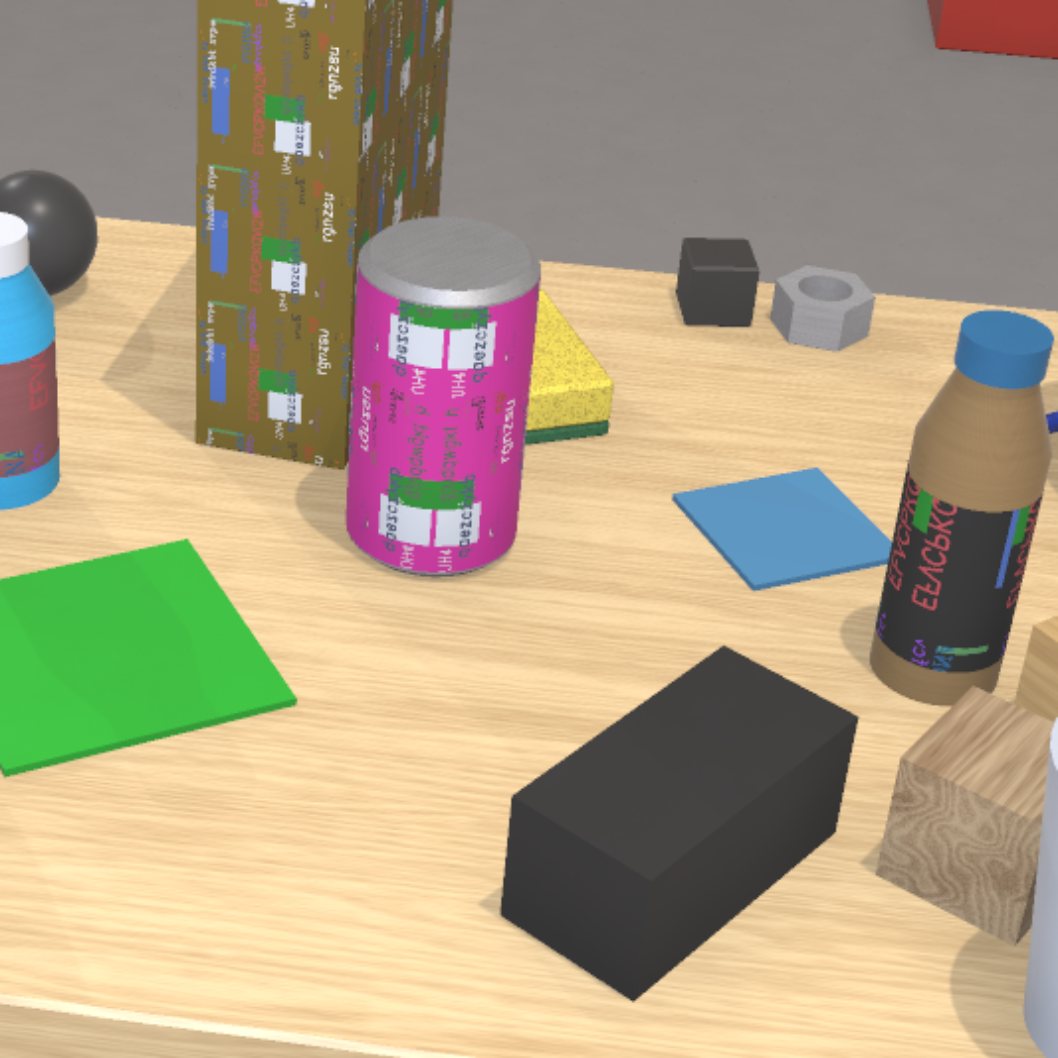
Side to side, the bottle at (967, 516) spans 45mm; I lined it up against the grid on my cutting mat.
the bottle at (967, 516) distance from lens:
787mm
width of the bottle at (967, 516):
45mm
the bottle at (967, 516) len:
144mm
